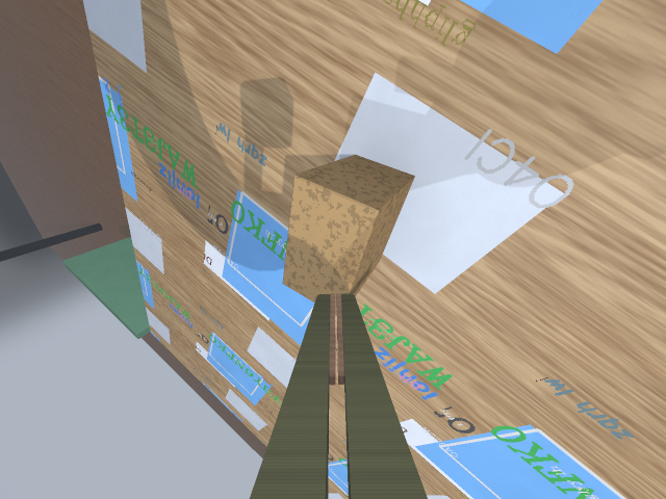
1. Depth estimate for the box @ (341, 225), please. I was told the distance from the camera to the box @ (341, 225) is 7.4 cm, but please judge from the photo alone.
approx. 10.3 cm
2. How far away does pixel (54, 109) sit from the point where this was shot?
approx. 166.8 cm
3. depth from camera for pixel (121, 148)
approx. 29.6 cm
